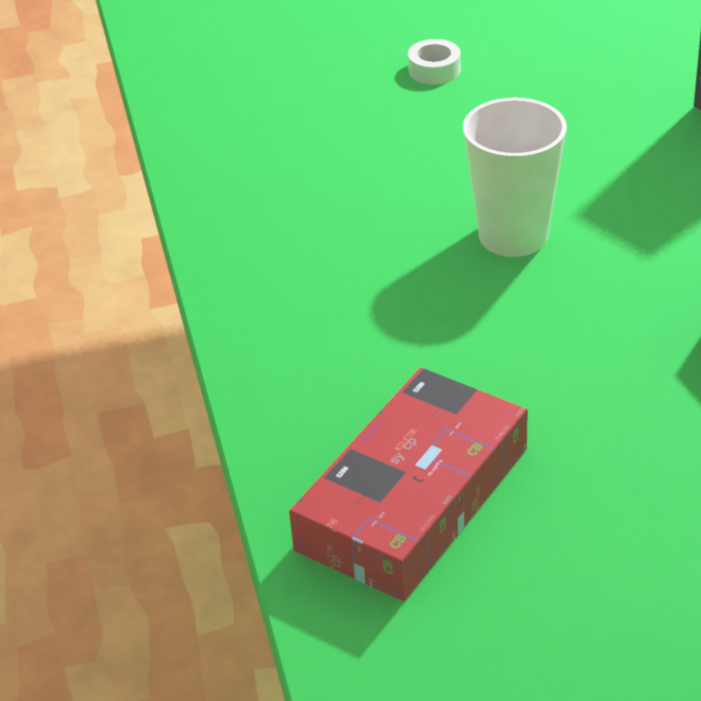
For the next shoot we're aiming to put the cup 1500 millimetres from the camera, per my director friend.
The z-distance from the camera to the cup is 1283 millimetres.
